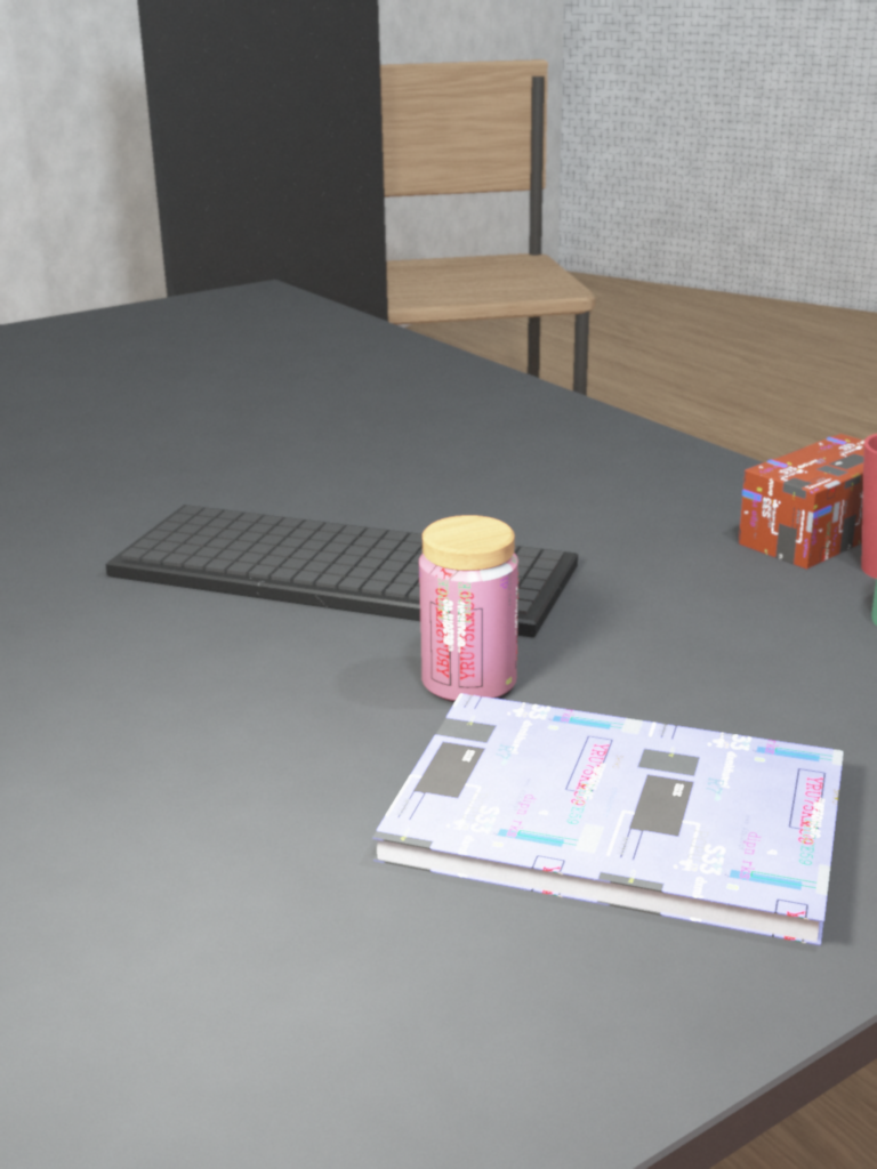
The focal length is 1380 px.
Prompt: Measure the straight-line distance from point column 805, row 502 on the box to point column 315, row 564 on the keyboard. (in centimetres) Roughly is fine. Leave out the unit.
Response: 39

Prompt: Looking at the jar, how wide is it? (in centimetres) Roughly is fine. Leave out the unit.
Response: 6

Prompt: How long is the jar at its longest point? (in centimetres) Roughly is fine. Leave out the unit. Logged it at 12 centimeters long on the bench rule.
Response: 12

